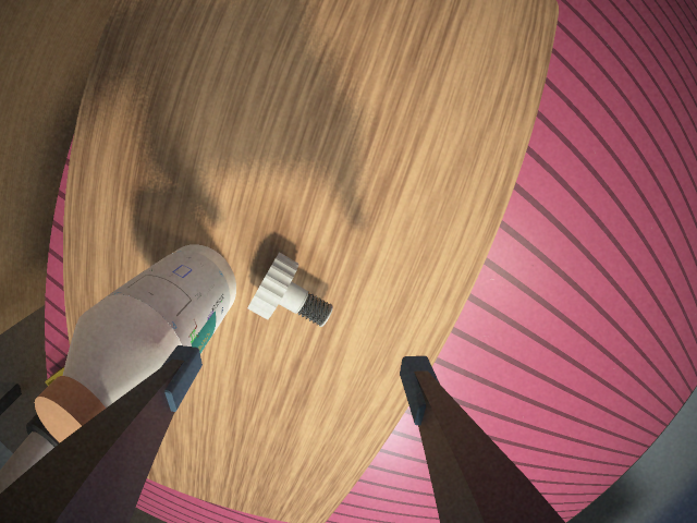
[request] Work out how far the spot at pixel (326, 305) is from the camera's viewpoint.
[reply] 18.8cm
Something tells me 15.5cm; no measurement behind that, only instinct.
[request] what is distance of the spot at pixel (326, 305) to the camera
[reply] 18.8cm
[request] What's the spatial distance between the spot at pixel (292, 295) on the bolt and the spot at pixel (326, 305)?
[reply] 2.2cm
